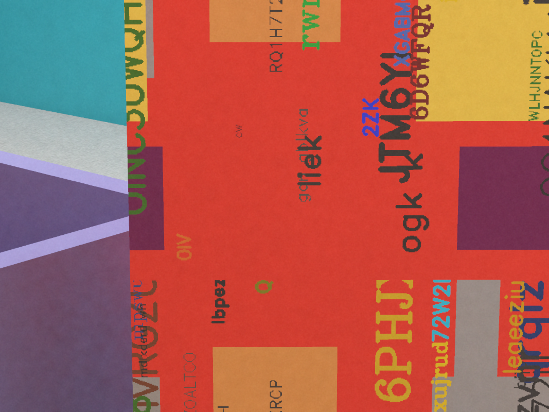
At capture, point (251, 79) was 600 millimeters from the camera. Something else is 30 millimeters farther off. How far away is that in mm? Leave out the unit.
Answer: 630
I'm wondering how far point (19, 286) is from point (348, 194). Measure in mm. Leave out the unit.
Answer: 138
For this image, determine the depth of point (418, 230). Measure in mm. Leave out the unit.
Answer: 614
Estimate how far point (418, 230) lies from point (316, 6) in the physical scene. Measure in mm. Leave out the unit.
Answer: 85
